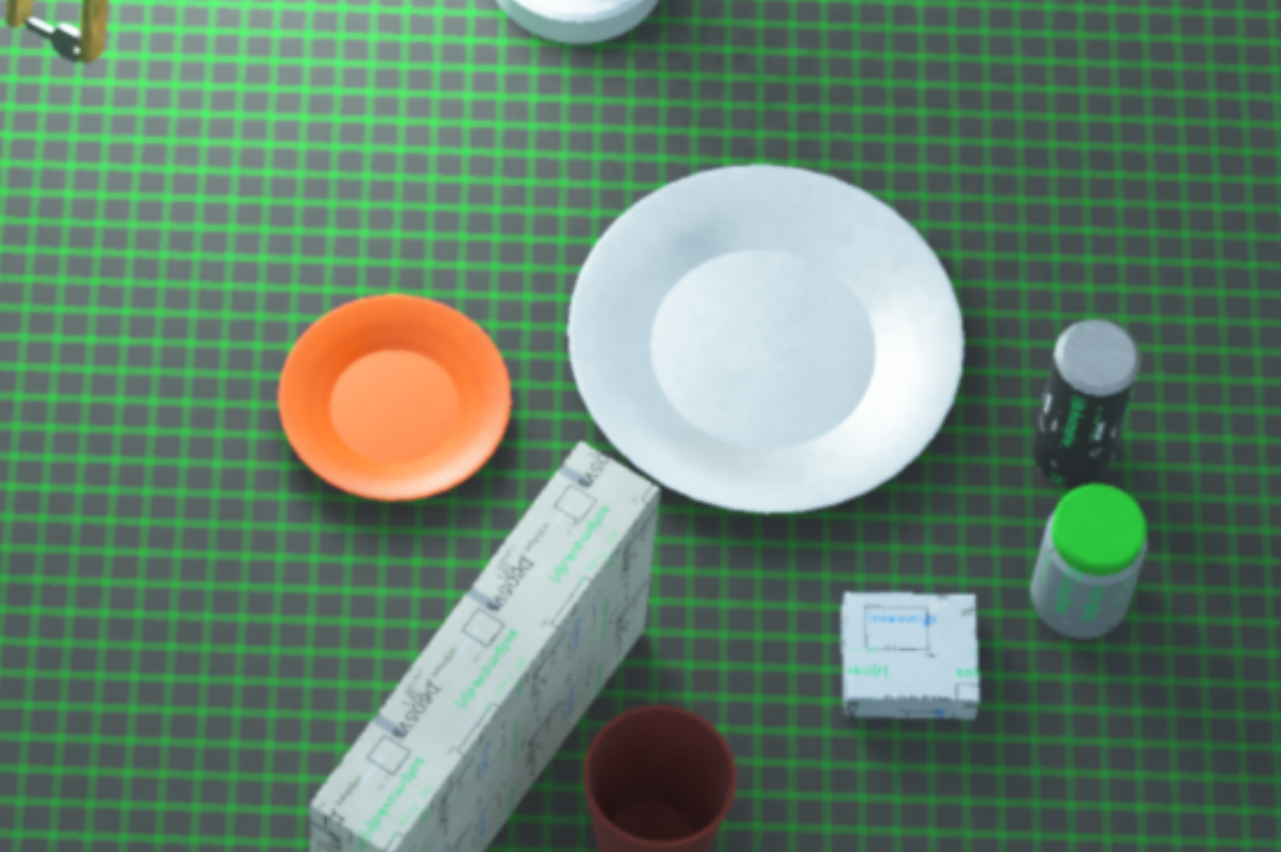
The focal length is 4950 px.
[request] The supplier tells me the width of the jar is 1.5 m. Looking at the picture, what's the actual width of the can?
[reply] 0.05 m
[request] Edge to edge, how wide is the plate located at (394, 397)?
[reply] 0.14 m
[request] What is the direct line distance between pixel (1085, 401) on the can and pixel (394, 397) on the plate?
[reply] 0.45 m
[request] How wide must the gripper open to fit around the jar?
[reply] About 0.06 m, going by the photo. Is 1.5 m a typo?
